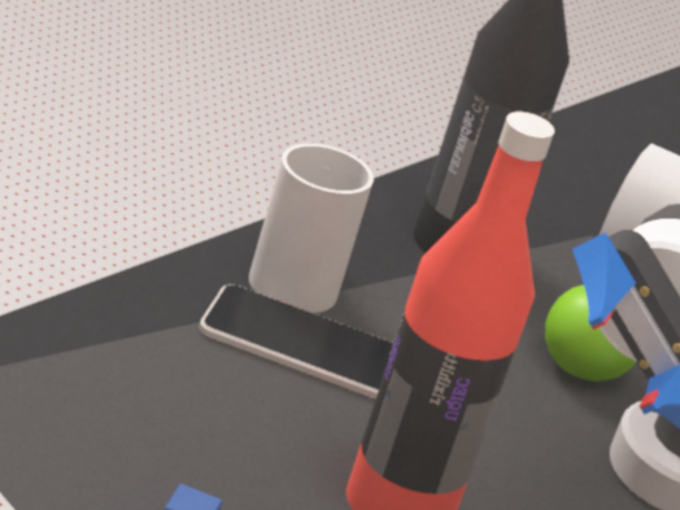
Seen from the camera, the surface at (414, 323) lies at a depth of 1407 mm.
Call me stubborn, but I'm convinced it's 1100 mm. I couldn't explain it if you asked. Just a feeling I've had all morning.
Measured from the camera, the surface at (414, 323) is 1407 mm away.
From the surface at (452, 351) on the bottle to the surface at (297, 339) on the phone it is 256 mm.
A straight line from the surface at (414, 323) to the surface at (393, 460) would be 99 mm long.
